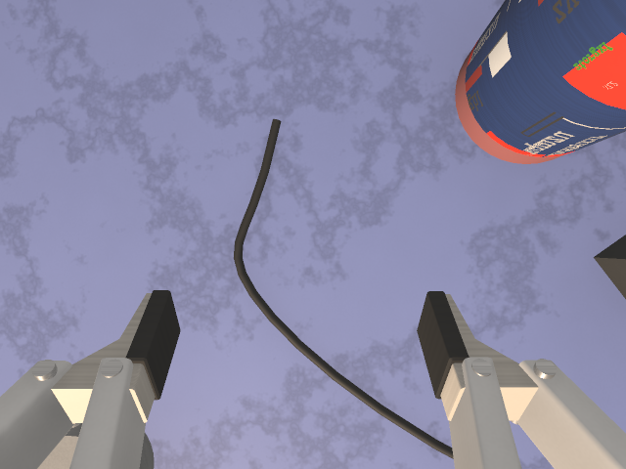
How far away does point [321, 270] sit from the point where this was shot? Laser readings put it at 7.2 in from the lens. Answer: 7.2 in
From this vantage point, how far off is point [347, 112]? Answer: Roughly 7.2 in
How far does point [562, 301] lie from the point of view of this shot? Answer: Roughly 6.9 in
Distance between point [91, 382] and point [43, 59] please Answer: Roughly 6.7 in
